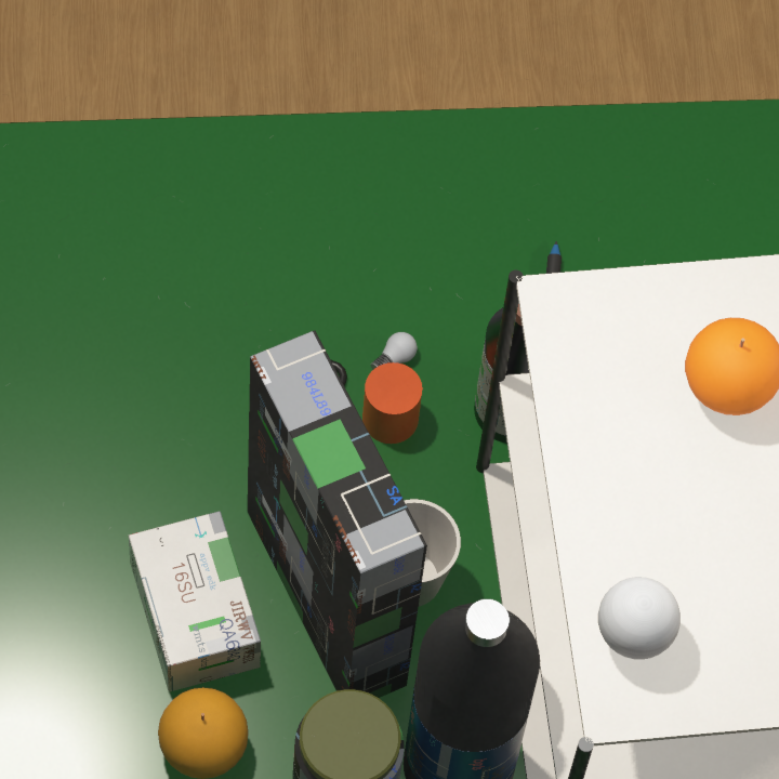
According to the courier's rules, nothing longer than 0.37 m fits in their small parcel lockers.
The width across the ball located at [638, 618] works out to 0.06 m.
